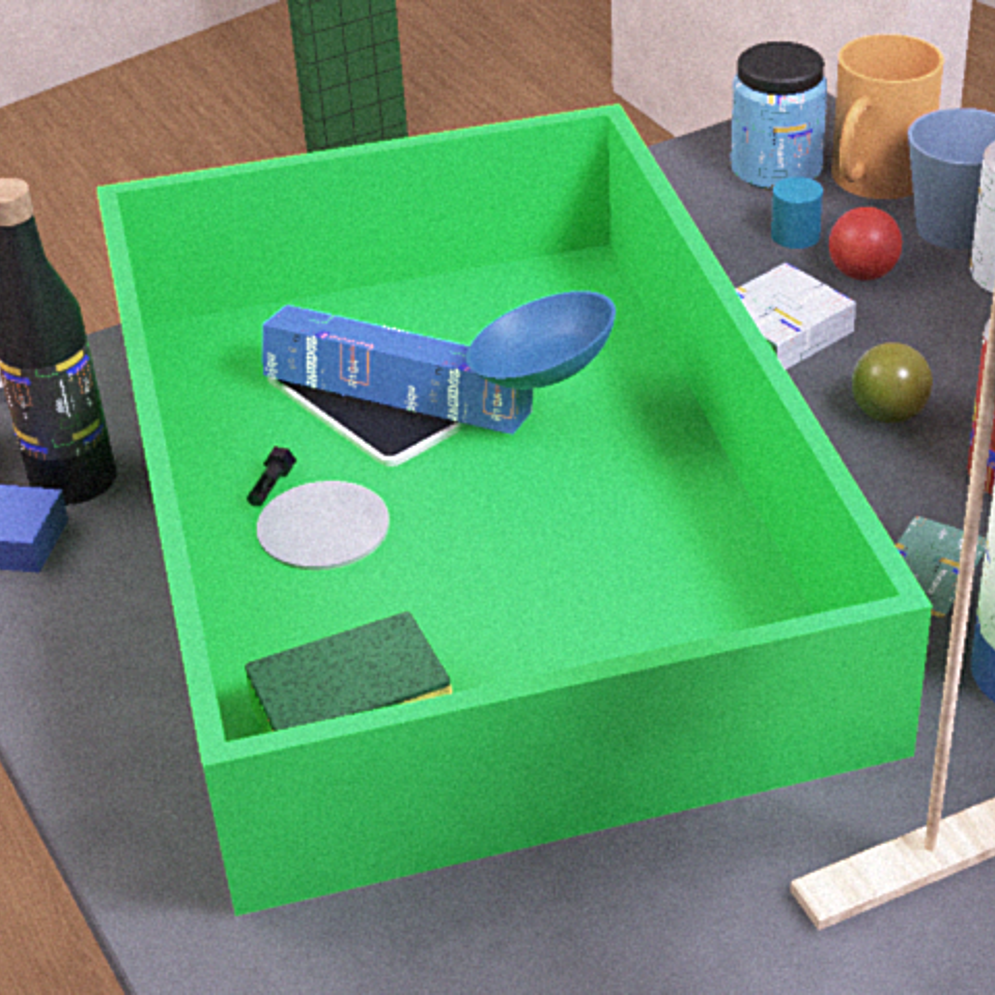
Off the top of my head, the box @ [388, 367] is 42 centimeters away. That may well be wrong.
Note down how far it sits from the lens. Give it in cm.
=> 140 centimeters.
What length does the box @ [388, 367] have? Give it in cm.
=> 20 centimeters.
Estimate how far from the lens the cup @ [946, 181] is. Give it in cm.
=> 154 centimeters.
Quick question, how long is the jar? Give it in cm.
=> 11 centimeters.
